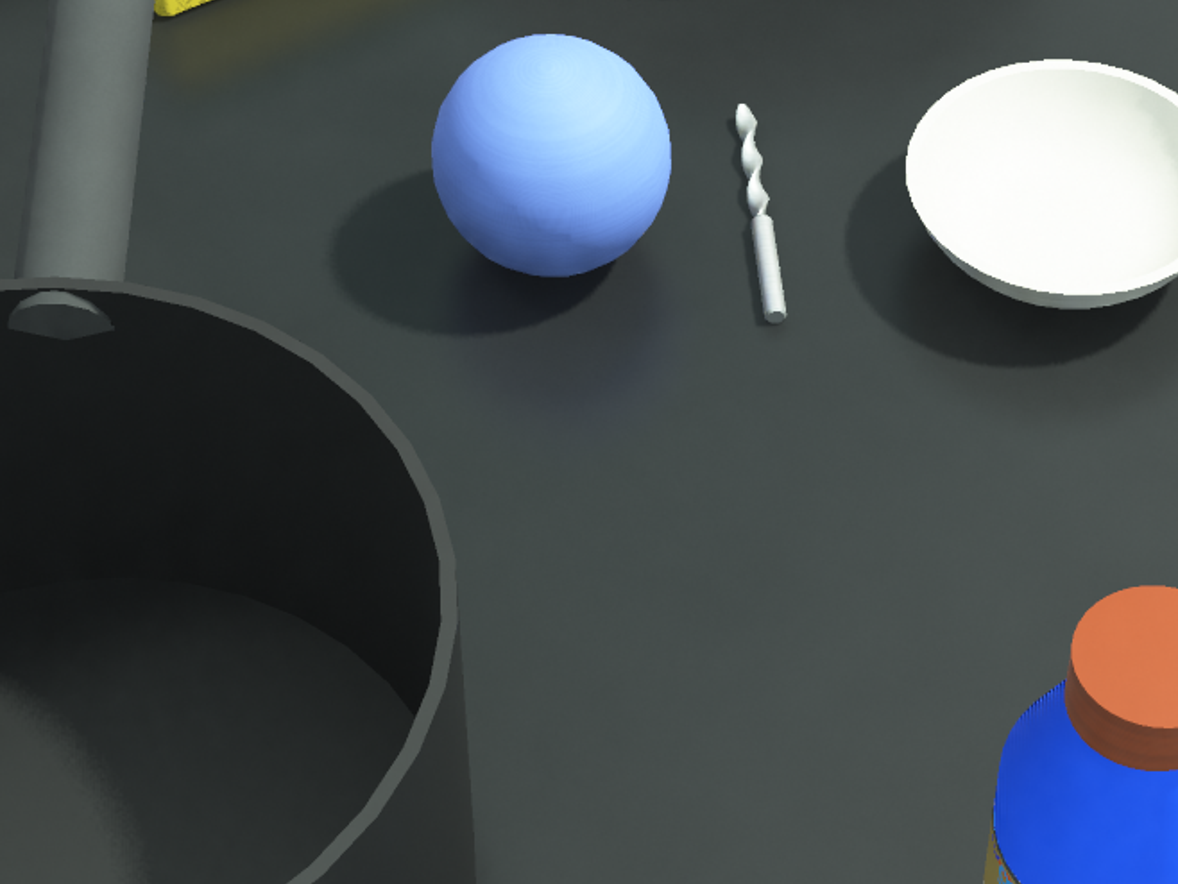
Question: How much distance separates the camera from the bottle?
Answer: 52.9 centimeters.

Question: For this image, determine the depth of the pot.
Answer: 65 centimeters.

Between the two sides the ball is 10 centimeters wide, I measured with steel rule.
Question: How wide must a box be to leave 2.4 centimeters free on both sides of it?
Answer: 14.8 centimeters.

